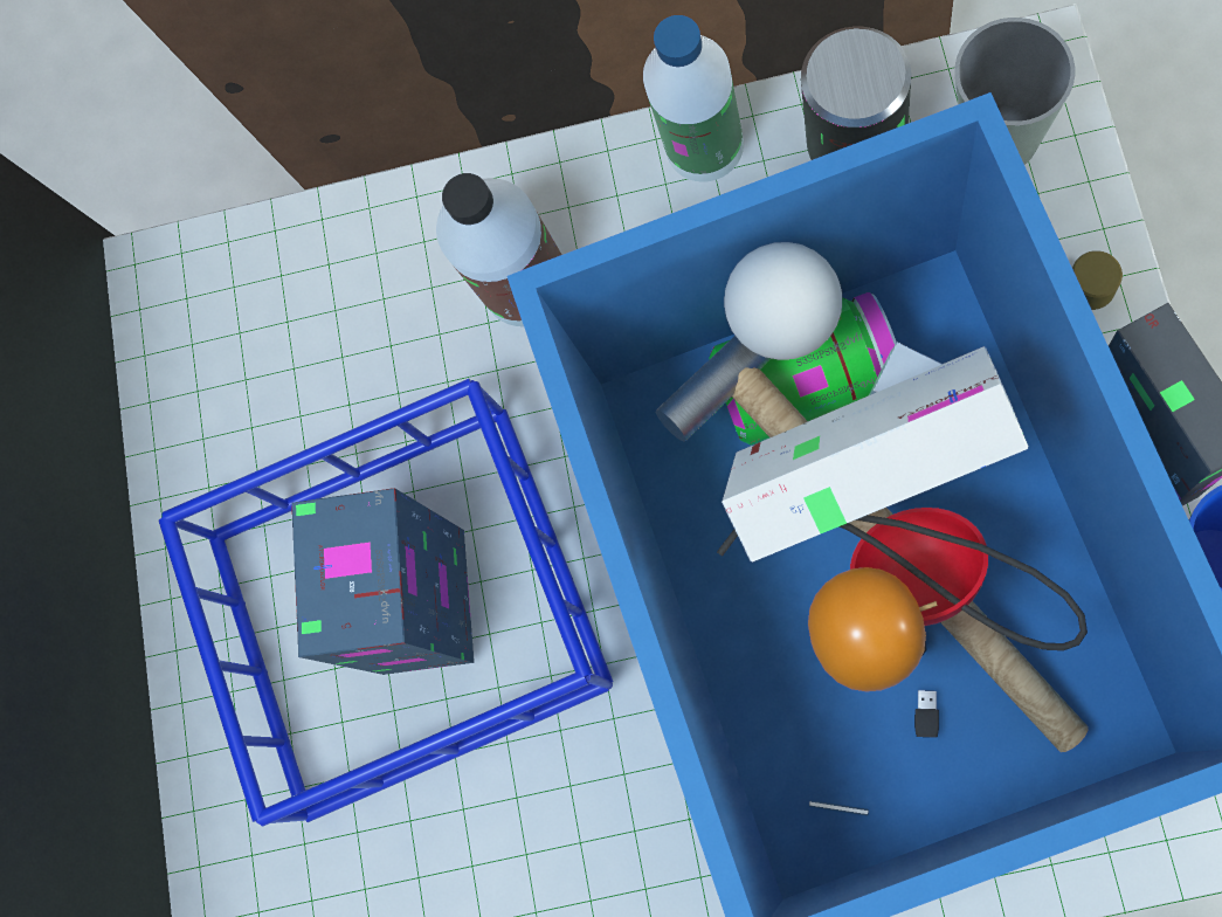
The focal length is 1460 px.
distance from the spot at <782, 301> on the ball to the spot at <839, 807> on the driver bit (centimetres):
34.5
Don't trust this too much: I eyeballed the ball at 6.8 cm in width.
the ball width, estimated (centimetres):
7
